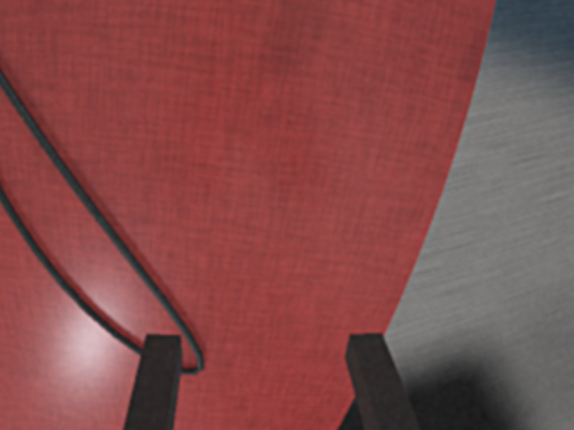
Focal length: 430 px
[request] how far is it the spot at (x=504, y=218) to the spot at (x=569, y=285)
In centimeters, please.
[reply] Somewhere around 8 cm.
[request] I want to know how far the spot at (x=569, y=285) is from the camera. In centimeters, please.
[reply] The camera is 22 cm from the spot at (x=569, y=285).
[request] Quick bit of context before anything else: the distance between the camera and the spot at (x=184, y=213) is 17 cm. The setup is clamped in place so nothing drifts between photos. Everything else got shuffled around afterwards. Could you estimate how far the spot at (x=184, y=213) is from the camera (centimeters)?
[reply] Depth: 17 cm.
